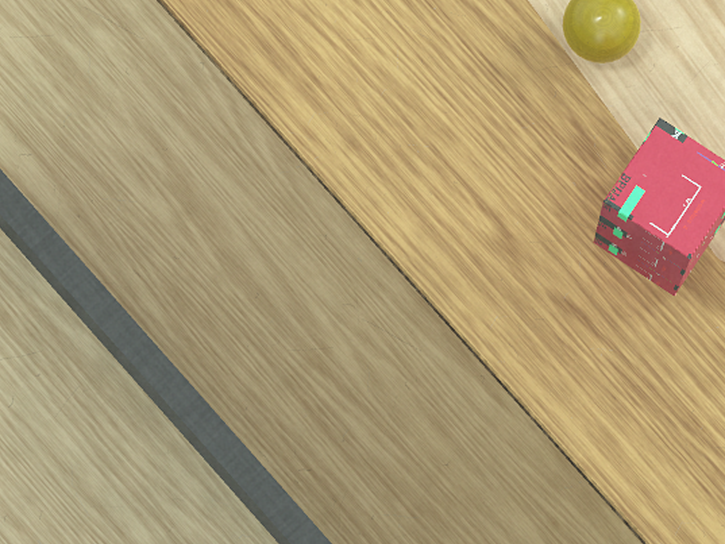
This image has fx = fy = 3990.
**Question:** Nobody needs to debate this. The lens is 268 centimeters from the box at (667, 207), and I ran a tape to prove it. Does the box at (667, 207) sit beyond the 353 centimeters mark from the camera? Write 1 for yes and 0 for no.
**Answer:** 0

